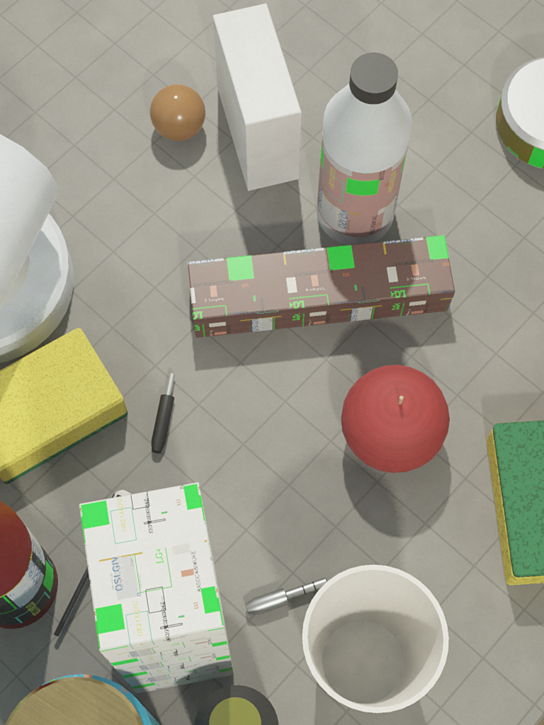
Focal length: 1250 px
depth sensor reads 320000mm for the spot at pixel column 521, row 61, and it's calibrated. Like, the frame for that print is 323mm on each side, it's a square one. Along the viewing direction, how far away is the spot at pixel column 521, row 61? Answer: Roughly 1007mm. The 320000mm figure must have the wrong number or unit.
